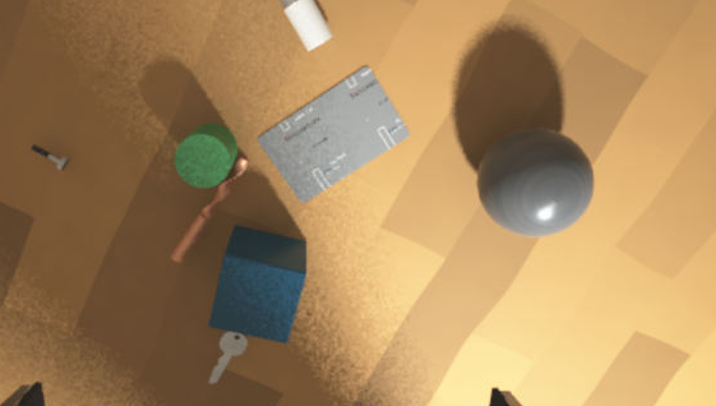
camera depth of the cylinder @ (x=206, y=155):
31.8 cm
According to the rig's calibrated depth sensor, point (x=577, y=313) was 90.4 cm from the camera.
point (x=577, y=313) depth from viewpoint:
90.4 cm
